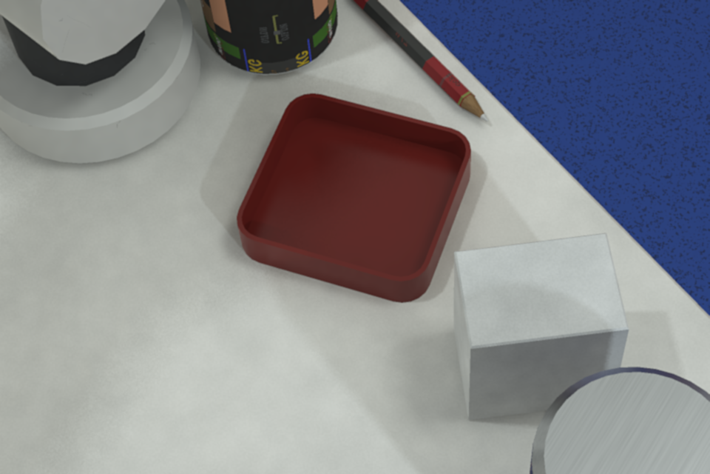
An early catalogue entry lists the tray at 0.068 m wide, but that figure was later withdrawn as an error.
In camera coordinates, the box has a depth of 0.578 m.
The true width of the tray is 0.093 m.
